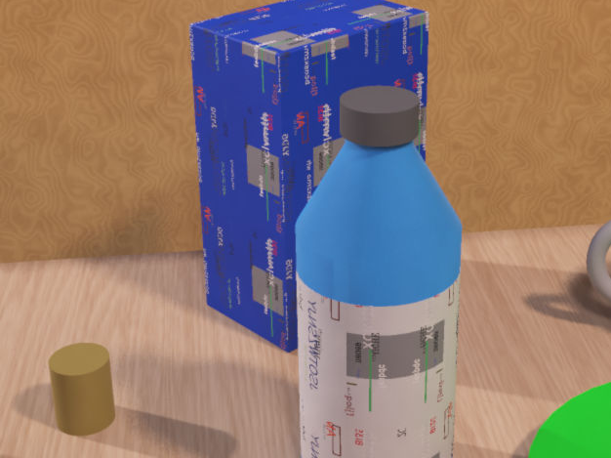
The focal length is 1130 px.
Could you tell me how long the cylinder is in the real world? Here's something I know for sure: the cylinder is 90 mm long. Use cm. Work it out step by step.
Actual size ≈ 9.0 cm (your figure)
No estimate is needed, so the answer is 9.0 cm.
